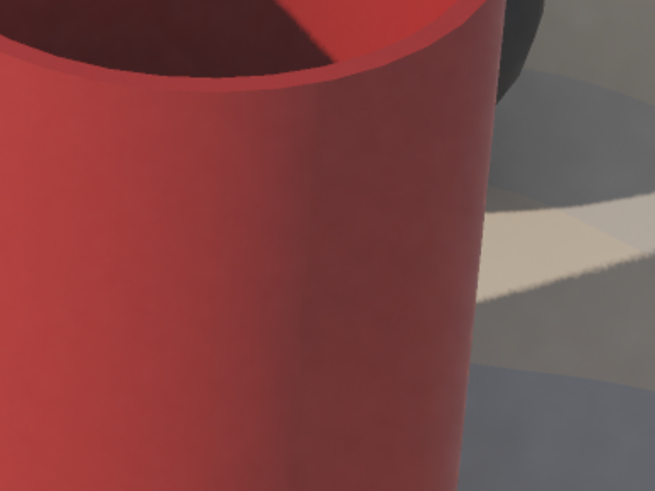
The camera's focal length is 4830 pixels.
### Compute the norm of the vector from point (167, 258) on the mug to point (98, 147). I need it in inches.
0.7 in

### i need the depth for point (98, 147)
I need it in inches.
22.7 in

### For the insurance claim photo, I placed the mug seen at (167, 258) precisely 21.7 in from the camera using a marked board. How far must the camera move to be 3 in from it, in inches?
18.7 in

